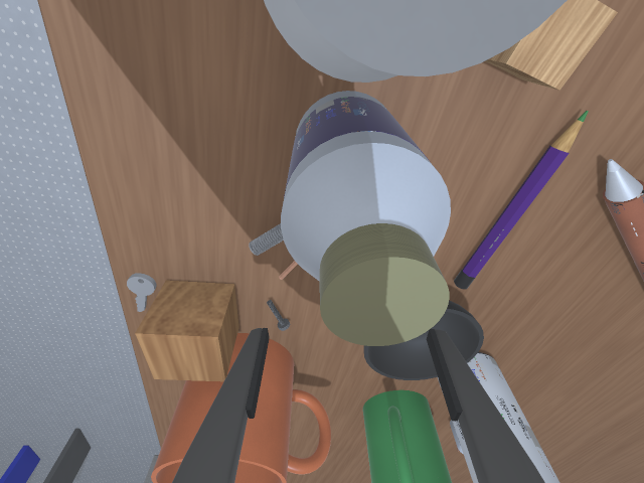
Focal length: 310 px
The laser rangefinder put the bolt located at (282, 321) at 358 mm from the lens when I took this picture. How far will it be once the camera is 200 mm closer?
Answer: It works out to 158 mm.
